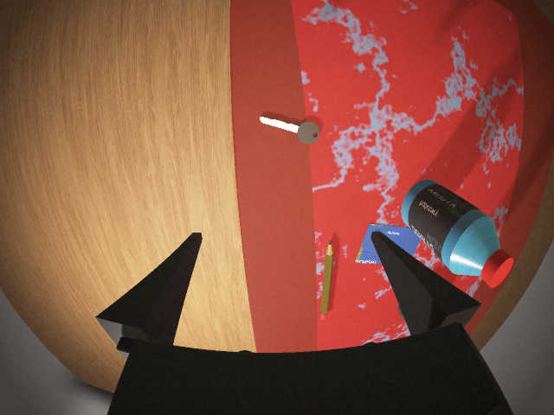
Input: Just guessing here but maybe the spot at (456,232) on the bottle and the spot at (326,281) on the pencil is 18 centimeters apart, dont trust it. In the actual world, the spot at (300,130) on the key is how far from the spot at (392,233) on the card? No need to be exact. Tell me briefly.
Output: I get 16 centimeters.
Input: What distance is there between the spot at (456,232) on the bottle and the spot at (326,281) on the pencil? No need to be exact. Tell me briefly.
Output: Close to 16 centimeters.
